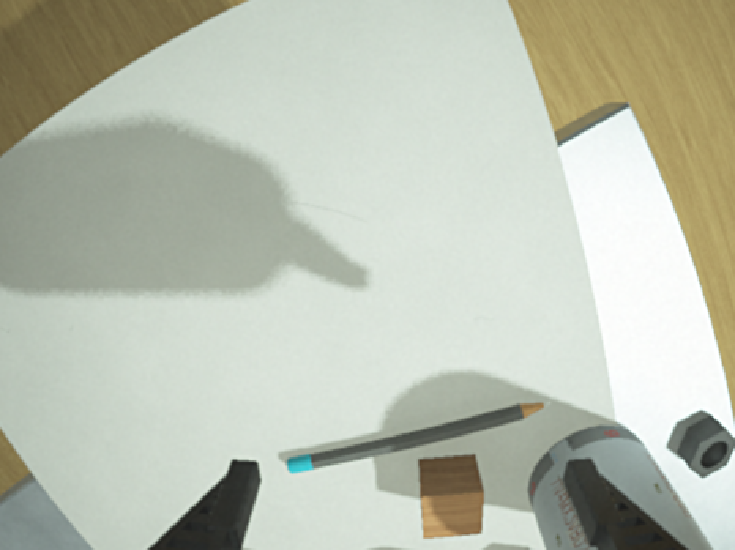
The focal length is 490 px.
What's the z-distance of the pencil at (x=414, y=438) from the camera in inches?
9.2 in
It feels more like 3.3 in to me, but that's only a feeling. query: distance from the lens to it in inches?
9.2 in
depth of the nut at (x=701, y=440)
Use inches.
8.8 in
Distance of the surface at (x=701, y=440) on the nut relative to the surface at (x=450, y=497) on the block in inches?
5.9 in
